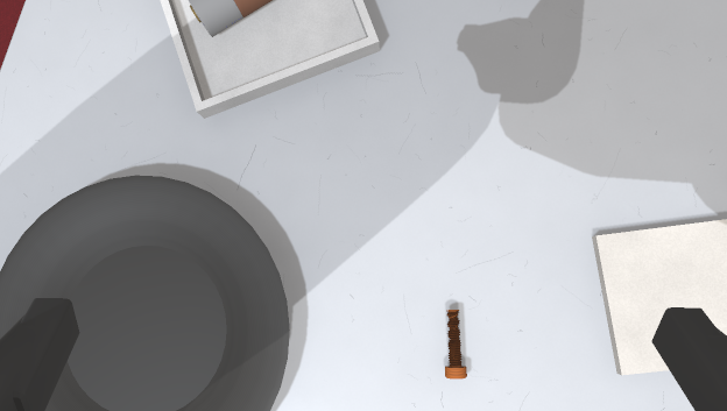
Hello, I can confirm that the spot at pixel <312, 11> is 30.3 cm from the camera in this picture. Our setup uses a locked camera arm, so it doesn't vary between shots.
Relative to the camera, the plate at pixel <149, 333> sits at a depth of 28.3 cm.
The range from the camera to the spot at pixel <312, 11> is 30.3 cm.
